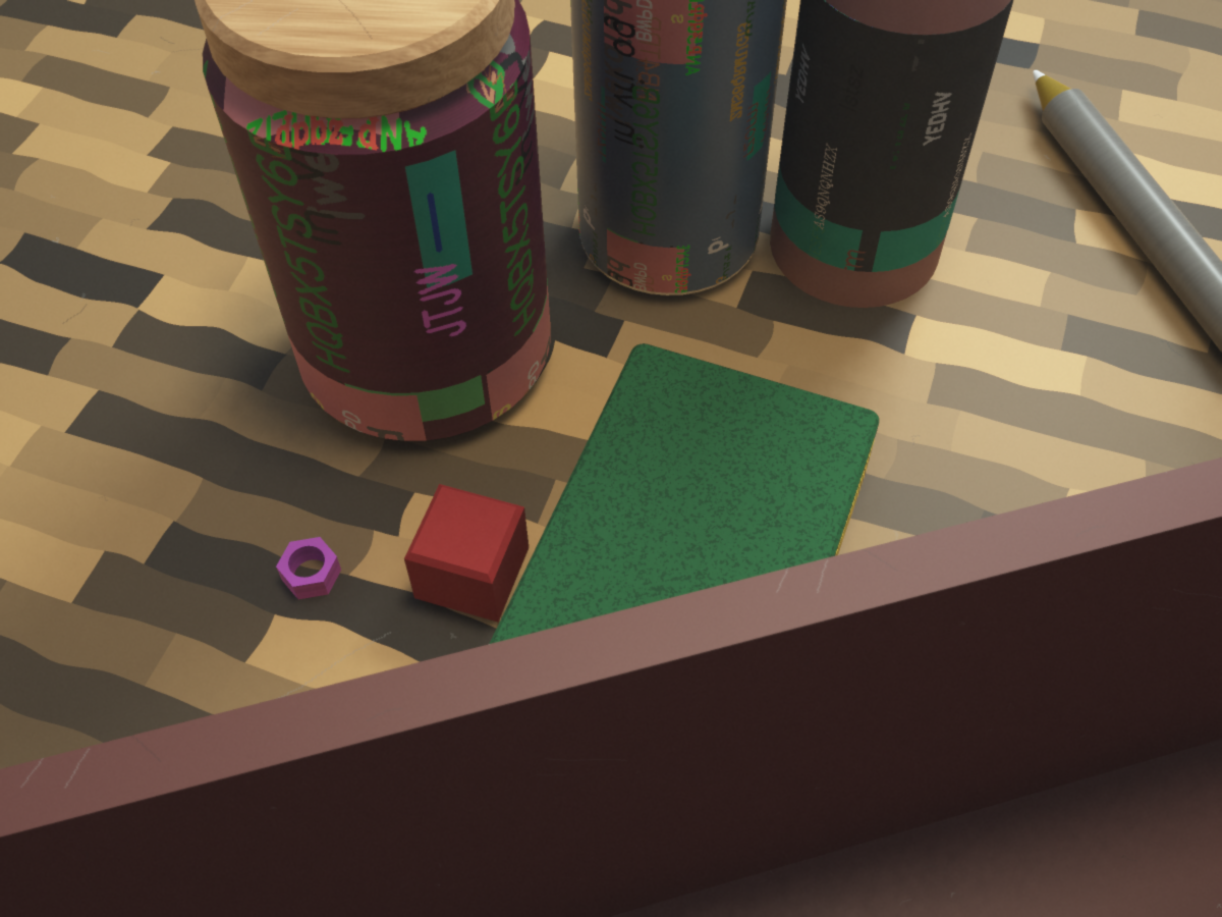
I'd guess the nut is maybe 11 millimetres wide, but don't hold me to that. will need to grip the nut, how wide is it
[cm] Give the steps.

Distance from the camera ≈ 32.3 cm
Opposite edges: (279, 573), (338, 563)
Apparent size = √((338 - 279)² + (573 - 563)²) = 60 px
Focal length ≈ 1320 px
Real size = distance from the camera · apparent size / focal length = 32.3 · 60 / 1320 = 1.5 cm
